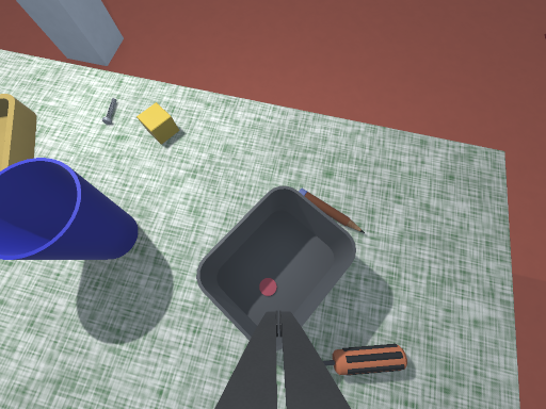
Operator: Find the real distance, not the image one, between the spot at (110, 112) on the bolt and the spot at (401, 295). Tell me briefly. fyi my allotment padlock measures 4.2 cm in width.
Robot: Approximately 44.5 cm.
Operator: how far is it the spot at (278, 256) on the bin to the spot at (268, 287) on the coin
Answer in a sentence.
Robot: I get 3.7 cm.
